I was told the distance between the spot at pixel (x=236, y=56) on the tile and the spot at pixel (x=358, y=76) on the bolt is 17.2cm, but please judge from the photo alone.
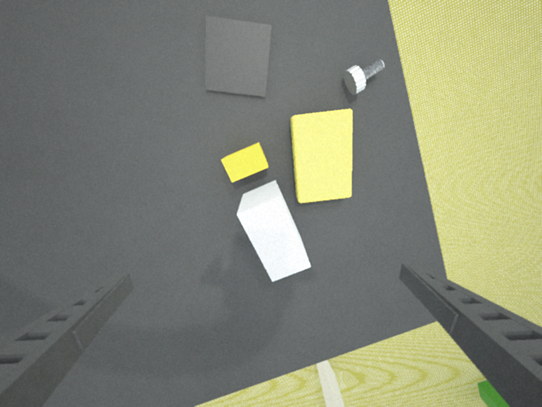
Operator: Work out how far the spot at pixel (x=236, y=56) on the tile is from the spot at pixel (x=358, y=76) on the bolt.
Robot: About 14.1cm
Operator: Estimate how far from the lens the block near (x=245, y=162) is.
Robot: About 25.7cm
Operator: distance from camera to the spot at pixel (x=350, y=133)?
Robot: About 25.7cm
